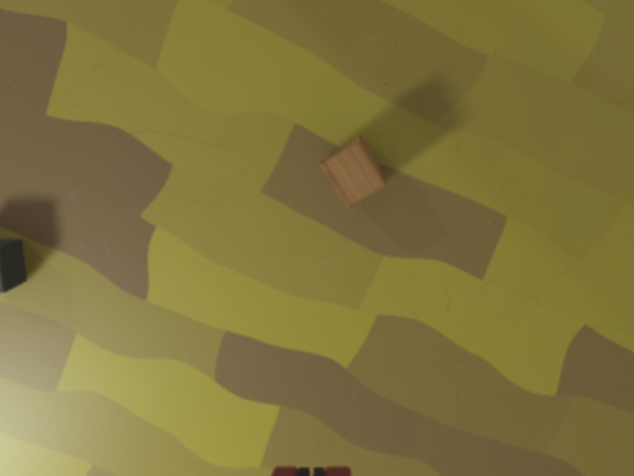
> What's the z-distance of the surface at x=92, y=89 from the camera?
It's about 37.5 cm away.
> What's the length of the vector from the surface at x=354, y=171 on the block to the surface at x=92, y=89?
Estimated: 14.8 cm.
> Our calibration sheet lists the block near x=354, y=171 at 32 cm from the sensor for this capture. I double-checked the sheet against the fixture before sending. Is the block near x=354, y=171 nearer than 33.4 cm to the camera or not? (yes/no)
Yes.
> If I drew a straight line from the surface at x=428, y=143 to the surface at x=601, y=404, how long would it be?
I get 17.4 cm.
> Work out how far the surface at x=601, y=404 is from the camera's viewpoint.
36 cm.
